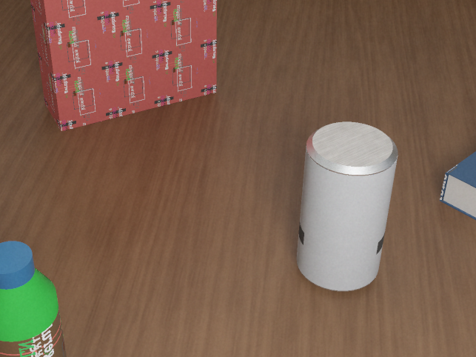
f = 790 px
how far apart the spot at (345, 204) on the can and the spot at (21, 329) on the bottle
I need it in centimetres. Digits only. 24.2
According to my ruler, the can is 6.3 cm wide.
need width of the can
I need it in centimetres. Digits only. 6.3
